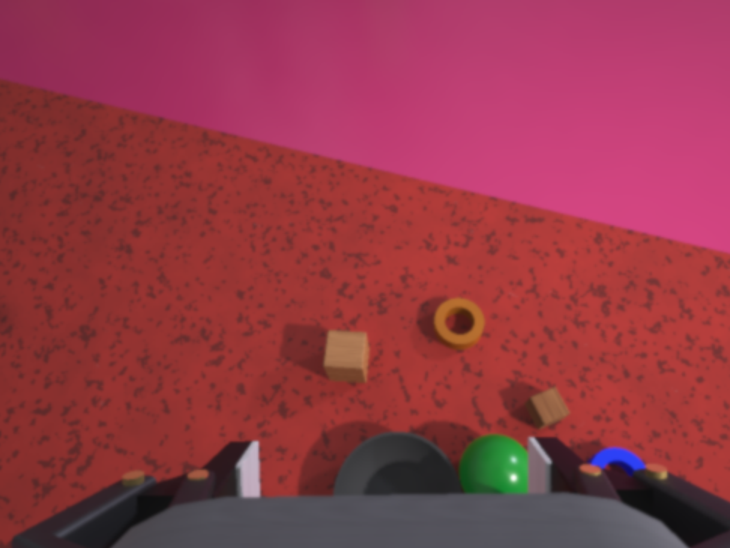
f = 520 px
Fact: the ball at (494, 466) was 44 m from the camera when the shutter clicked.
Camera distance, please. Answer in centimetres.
I think there's been a mix-up: it looks like 44 cm, not 44 m.
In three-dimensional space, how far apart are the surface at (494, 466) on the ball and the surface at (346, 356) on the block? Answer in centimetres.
16.7 cm or so.
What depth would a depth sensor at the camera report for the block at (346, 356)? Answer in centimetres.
That's 50.8 cm.
